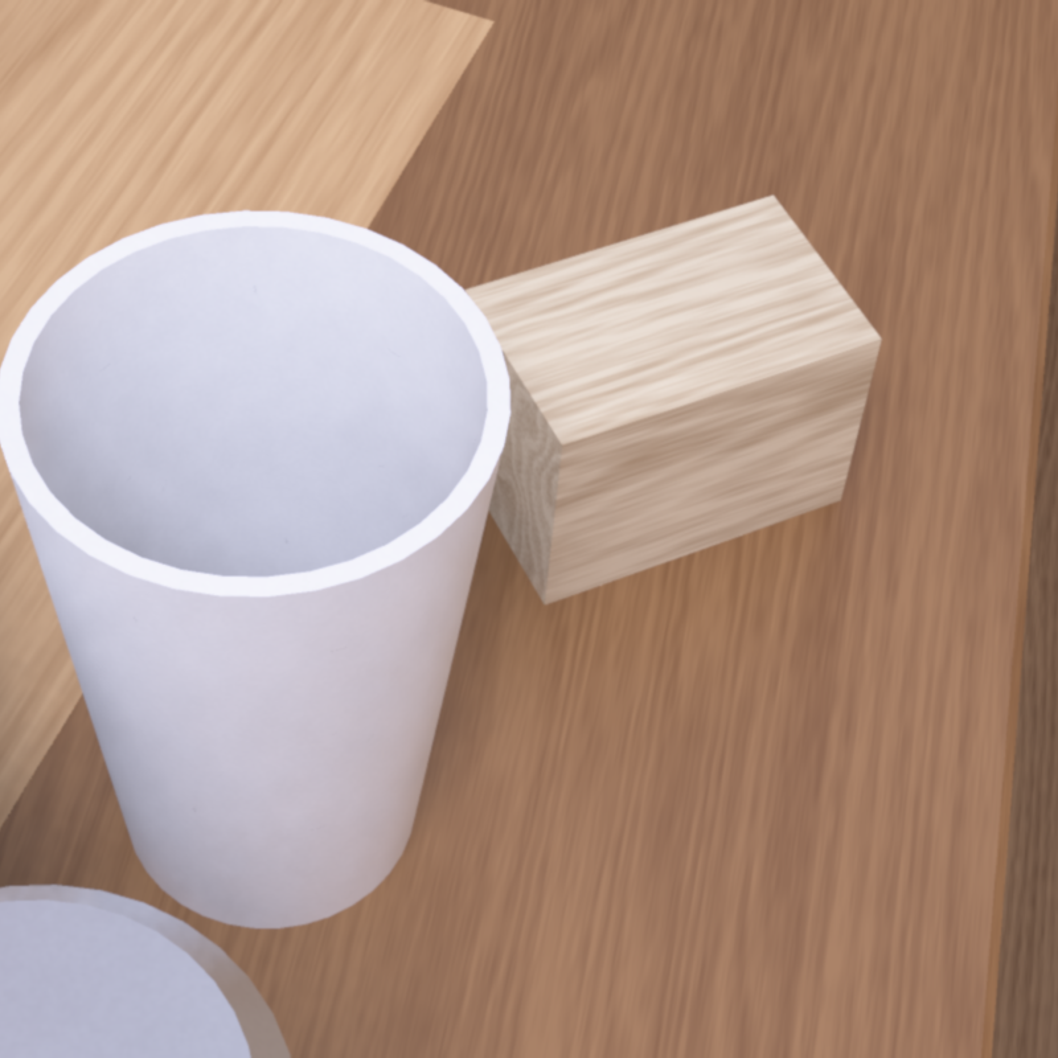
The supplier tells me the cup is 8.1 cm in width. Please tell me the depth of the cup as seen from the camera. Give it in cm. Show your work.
Physical size ≈ 8.1 cm (given)
Edges: (62, 630), (493, 488)
Apparent size = √((493 − 62)² + (630 − 488)²) = 454 px
Focal length ≈ 2470 px
Distance = focal length × physical size ÷ apparent size = 2470 × 8.1 ÷ 454 = 44.1 cm
